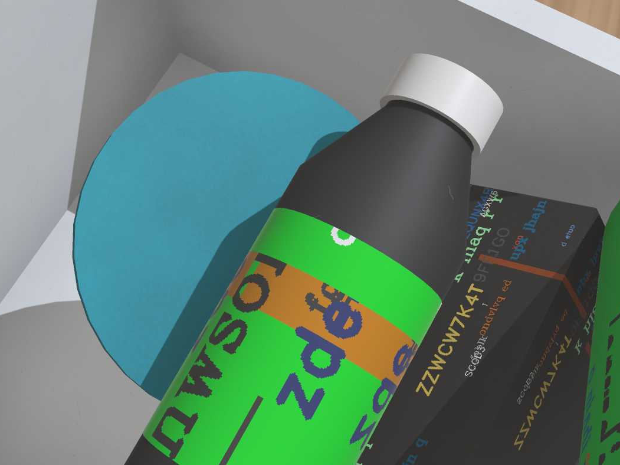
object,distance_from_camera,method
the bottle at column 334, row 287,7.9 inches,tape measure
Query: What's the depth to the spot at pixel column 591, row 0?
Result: 15.3 inches
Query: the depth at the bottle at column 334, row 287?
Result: 7.9 inches
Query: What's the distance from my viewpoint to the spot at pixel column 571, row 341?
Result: 10.1 inches
